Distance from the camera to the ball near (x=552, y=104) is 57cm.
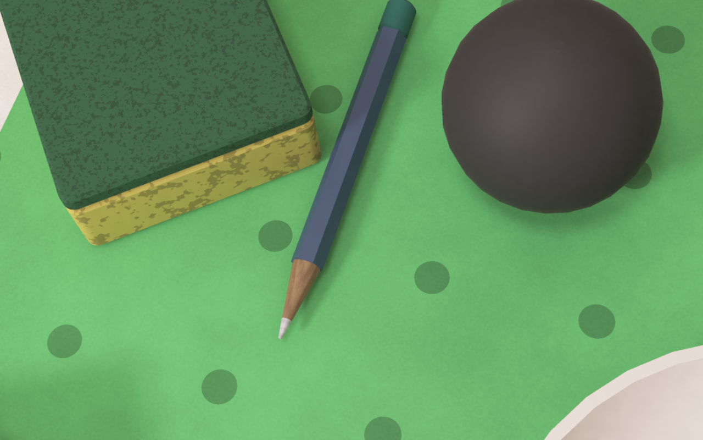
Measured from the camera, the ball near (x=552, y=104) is 57cm away.
